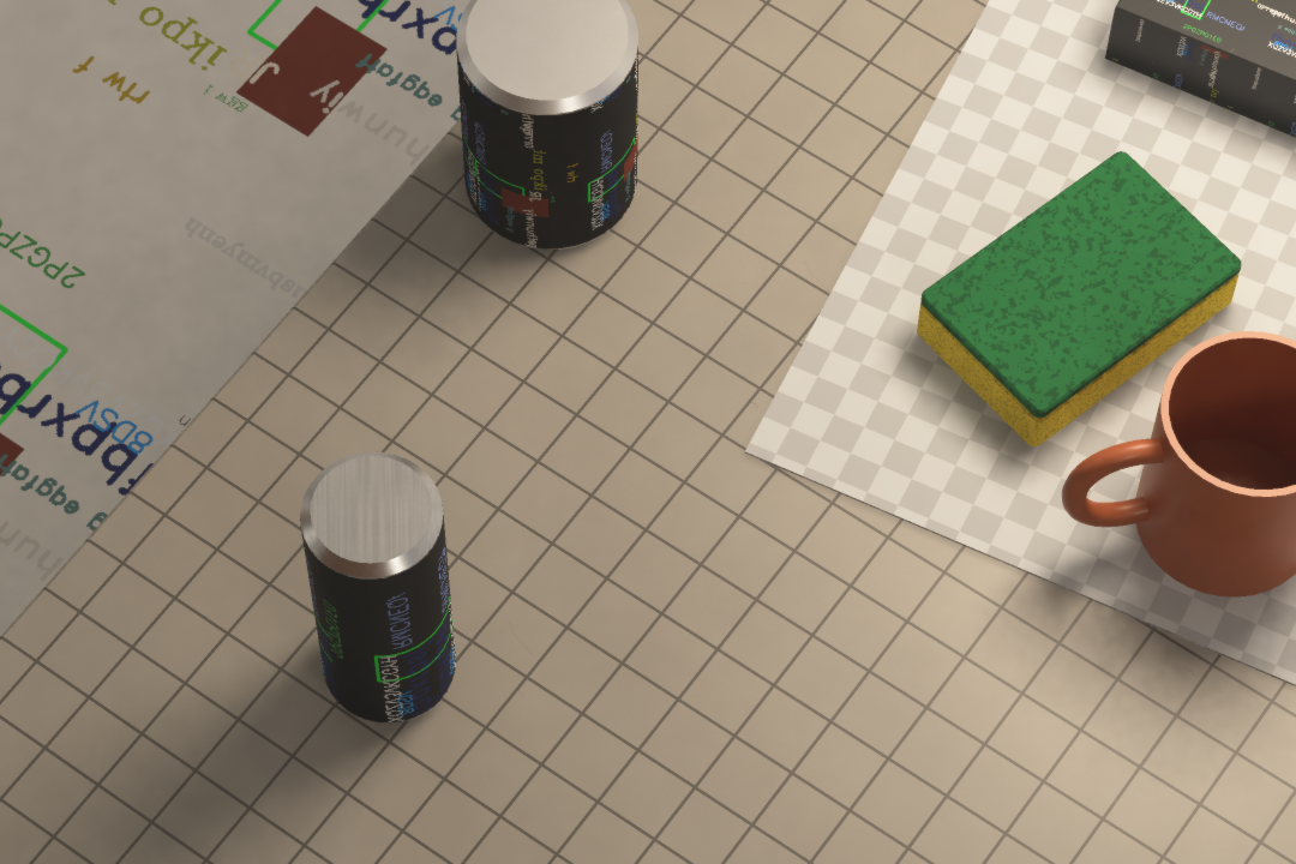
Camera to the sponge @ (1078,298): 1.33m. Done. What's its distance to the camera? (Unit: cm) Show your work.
Distance from the camera ≈ 133.0 cm (your figure)
Answer: 133.0 cm
